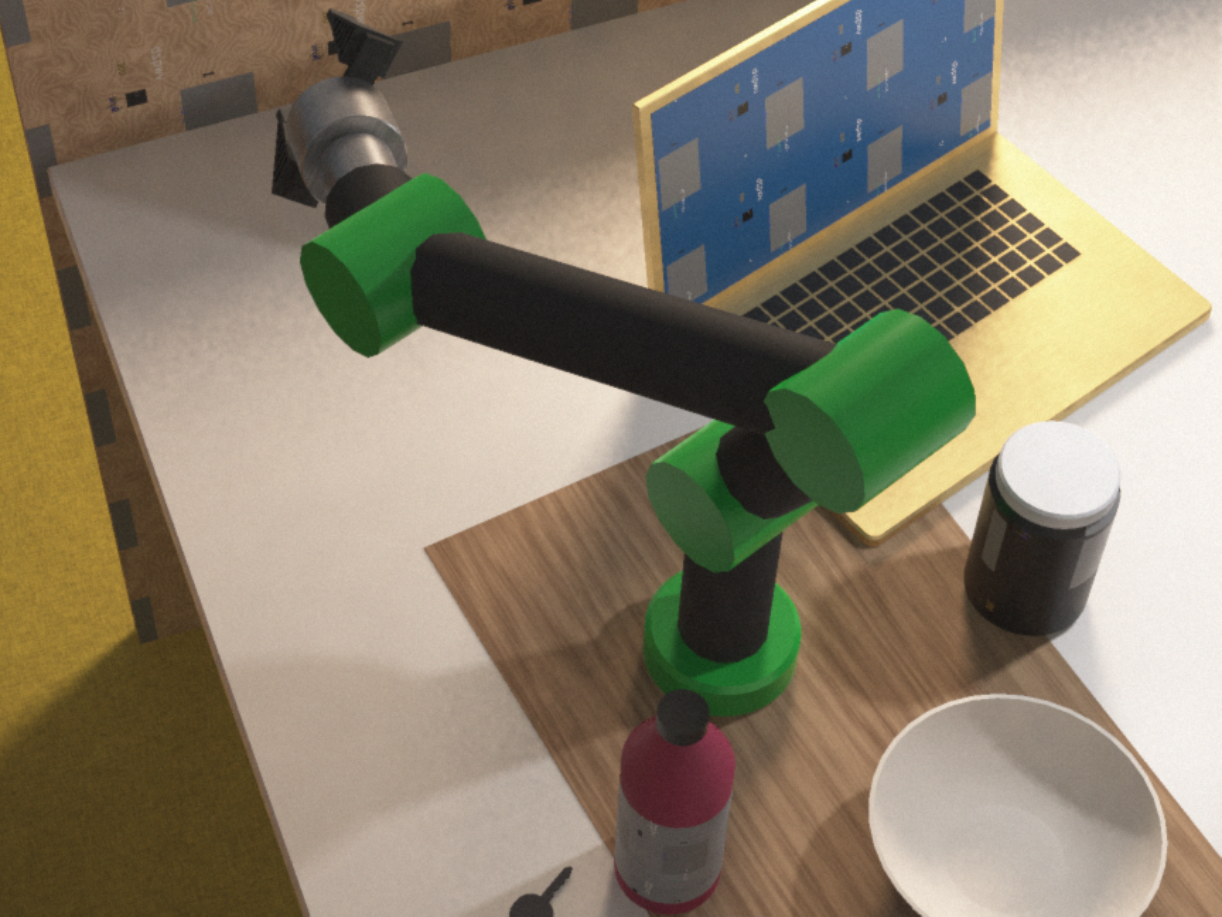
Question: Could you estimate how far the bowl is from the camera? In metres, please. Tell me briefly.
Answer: Close to 1.55 meters.

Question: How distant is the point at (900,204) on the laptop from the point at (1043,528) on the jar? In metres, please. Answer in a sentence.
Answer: I'd say 0.4 meters.

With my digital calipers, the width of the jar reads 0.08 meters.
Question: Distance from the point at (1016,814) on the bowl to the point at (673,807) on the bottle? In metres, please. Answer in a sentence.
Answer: I get 0.27 meters.

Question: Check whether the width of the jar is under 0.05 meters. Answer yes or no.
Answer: No

